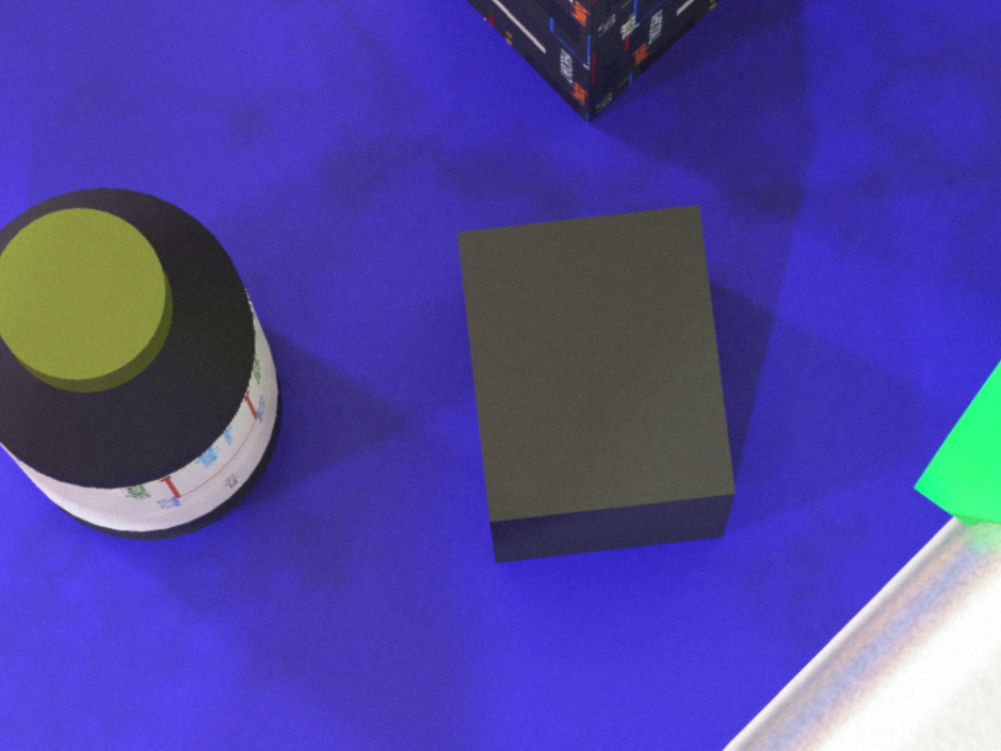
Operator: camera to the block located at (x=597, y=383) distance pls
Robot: Around 744 mm
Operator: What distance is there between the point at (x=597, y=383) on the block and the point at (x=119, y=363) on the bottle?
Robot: Around 101 mm
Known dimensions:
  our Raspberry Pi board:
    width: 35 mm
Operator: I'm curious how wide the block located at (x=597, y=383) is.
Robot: Around 46 mm
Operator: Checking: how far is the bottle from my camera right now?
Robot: Around 685 mm
